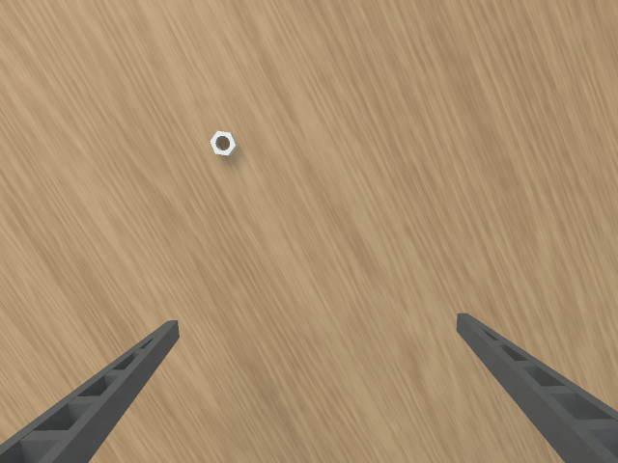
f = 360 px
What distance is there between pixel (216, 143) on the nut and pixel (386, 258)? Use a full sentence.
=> From pixel (216, 143) on the nut to pixel (386, 258) it is 0.092 m.
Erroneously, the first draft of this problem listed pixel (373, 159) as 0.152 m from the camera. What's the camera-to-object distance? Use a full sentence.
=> Pixel (373, 159) has a depth from the camera of 0.158 m.
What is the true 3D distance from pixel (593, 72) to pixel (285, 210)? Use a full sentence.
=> Pixel (593, 72) and pixel (285, 210) are 0.142 m apart.
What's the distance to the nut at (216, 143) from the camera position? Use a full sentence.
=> The range from the camera to the nut at (216, 143) is 0.156 m.
